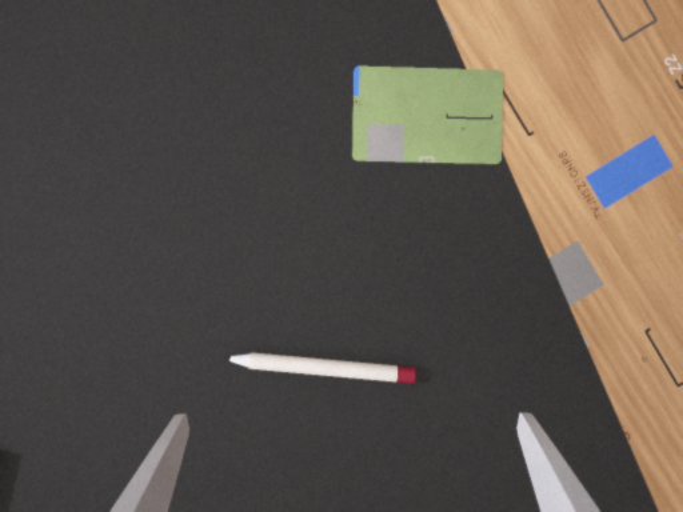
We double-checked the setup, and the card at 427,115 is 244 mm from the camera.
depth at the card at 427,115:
244 mm
